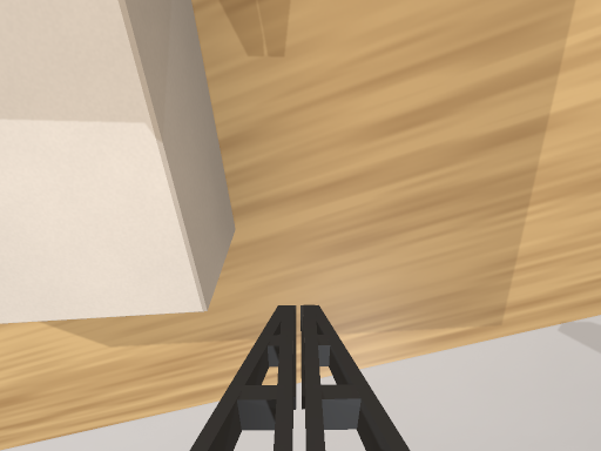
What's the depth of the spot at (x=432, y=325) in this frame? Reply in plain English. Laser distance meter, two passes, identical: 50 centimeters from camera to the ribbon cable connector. Close to 15.3 centimeters.
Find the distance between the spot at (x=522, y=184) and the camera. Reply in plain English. I'd say 12.3 centimeters.
